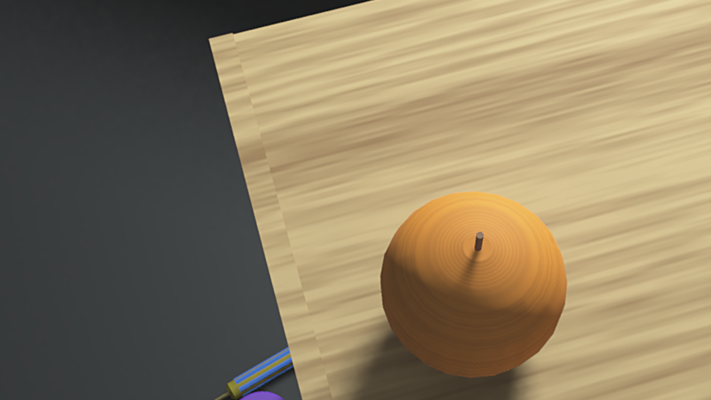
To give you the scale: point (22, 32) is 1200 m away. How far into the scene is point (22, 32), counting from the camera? About 1198 millimetres, going by the photo. Is 1200 m a typo?
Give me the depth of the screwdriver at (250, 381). 978 millimetres.
